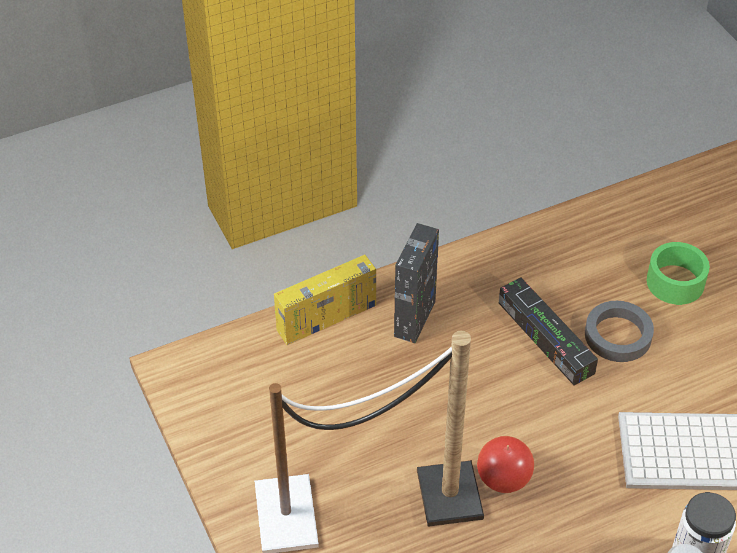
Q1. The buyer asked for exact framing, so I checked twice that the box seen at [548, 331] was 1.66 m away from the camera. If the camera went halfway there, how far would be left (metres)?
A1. 0.83 m

